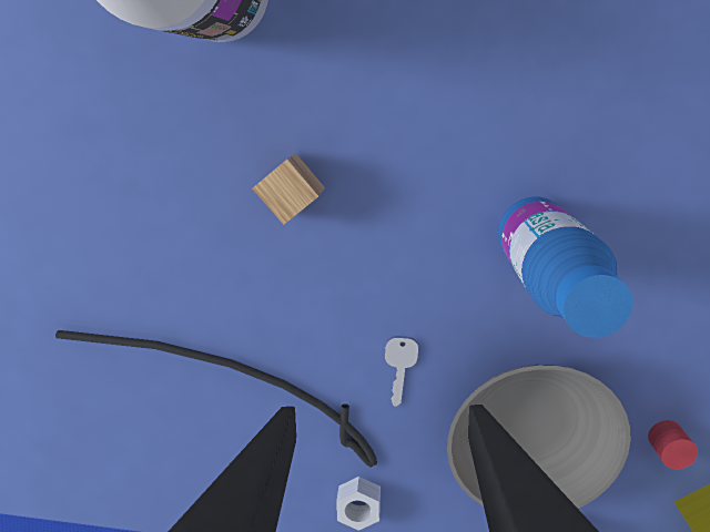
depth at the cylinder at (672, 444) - 37cm
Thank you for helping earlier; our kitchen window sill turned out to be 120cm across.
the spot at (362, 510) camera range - 43cm
